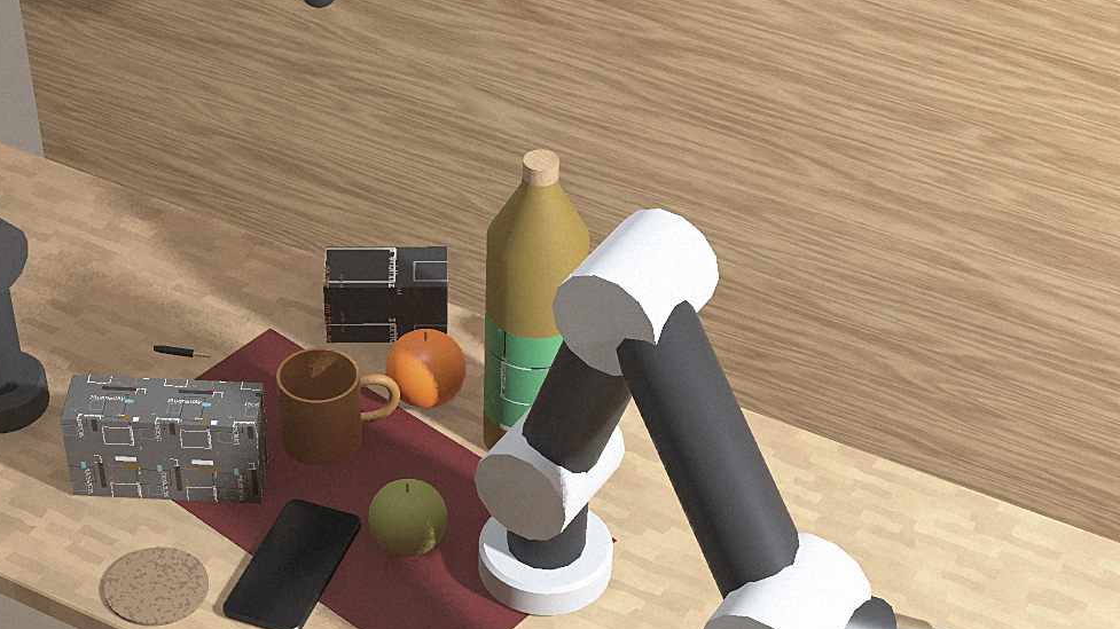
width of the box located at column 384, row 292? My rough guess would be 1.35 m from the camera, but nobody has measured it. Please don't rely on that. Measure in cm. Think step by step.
Depth ≈ 201.1 cm
Edges: (323, 294), (446, 294)
Span in pixels = 446 - 323 = 123 px
Focal length ≈ 2100 px
Physical span = depth * span in pixels / focal length = 201.1 * 123 / 2100 = 11.8 cm
